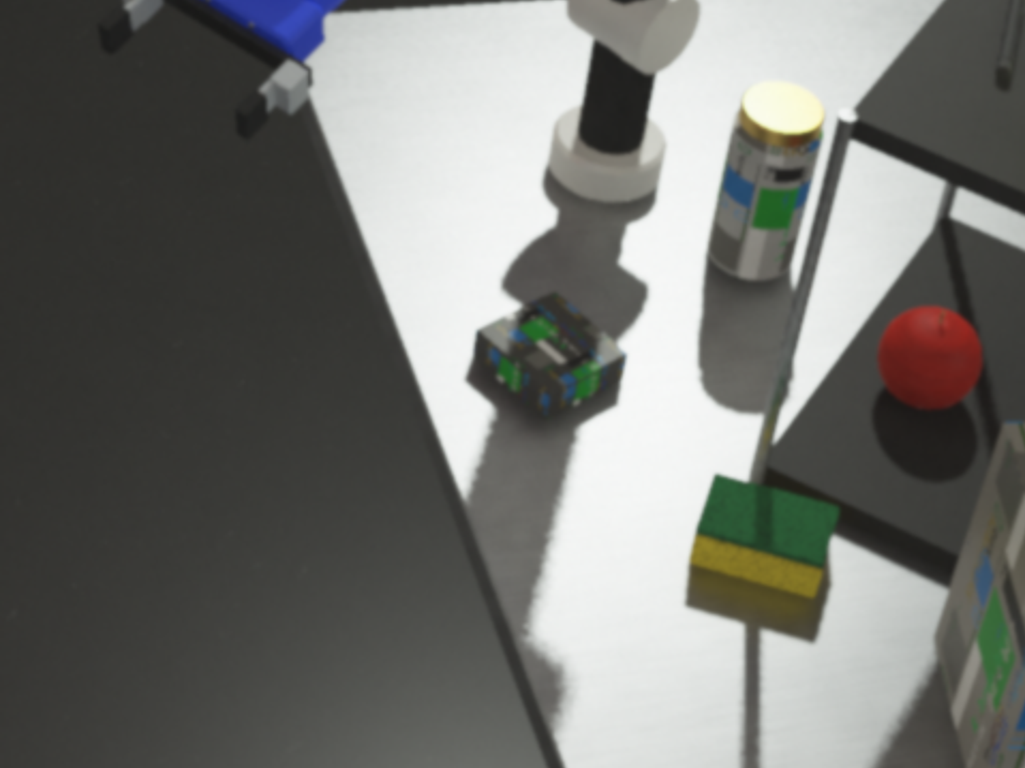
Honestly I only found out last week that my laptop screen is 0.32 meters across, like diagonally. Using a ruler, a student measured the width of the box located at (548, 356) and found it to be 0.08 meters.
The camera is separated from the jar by 1.83 meters.
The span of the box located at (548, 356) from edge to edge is 0.08 meters.
